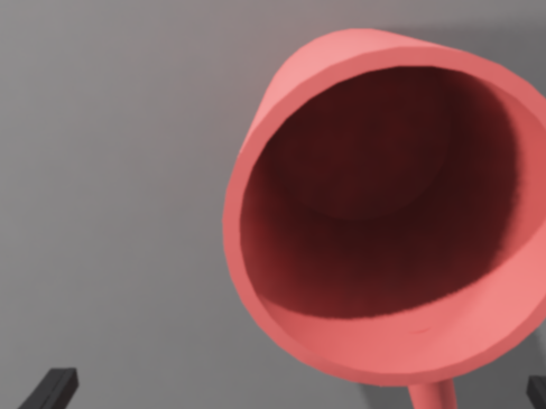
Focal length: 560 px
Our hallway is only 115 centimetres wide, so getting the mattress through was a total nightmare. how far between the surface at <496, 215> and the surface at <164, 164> 11 centimetres
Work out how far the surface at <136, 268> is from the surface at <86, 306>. 2.6 centimetres
